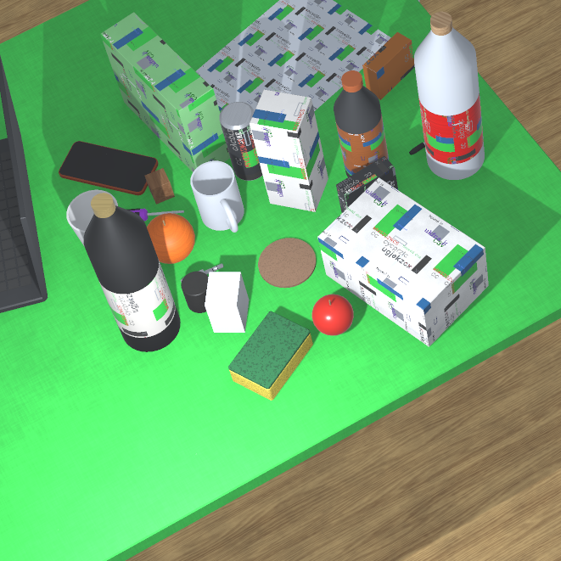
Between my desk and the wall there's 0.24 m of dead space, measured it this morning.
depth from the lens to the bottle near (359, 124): 2.55 m
